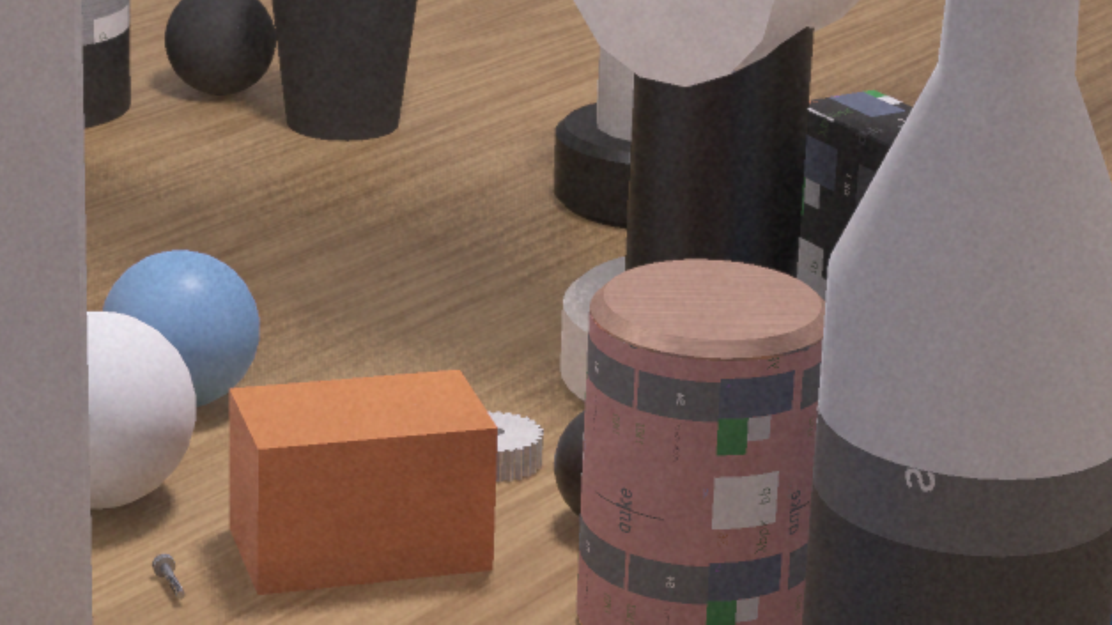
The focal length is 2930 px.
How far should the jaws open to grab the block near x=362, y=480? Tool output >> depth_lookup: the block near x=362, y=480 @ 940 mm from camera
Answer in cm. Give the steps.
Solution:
Depth = 94.0 cm (as stated)
Edges: (231, 492), (494, 471)
Span in pixels = √((494 - 231)² + (492 - 471)²) = 264 px
Actual span = depth × span in pixels / focal length = 94.0 × 264 / 2930 = 8.5 cm
